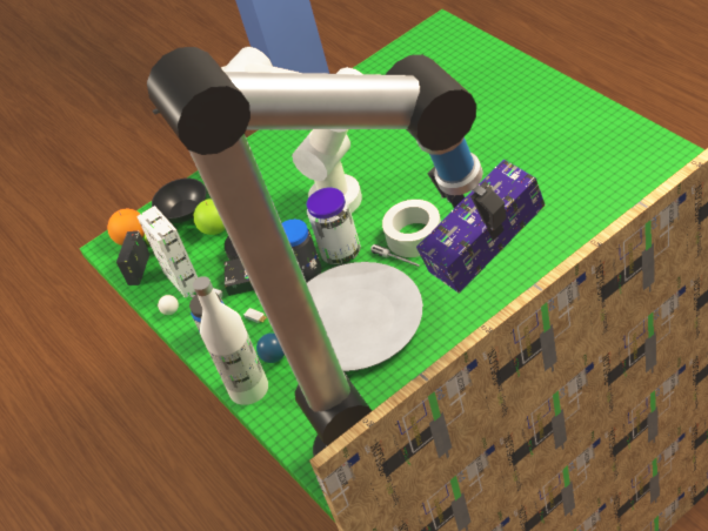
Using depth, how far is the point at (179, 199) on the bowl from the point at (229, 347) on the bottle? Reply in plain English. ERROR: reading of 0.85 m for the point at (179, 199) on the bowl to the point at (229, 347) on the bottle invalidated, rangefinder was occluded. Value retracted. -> Roughly 0.63 m in a straight line.
